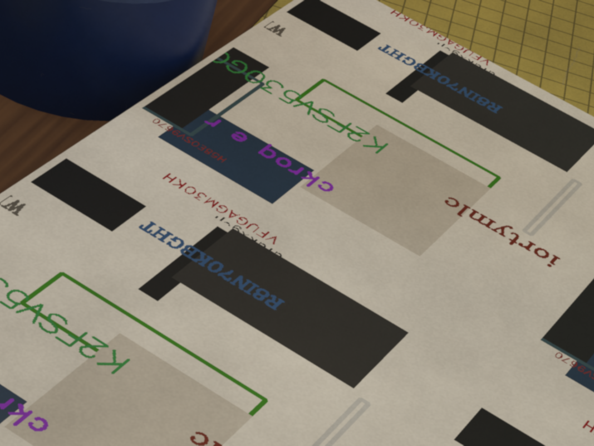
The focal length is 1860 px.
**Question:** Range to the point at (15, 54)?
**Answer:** Approximately 515 millimetres.

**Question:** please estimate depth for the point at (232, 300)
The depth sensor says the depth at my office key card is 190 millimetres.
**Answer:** I'd say 455 millimetres.

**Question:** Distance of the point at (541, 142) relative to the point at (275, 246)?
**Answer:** Just about 107 millimetres.

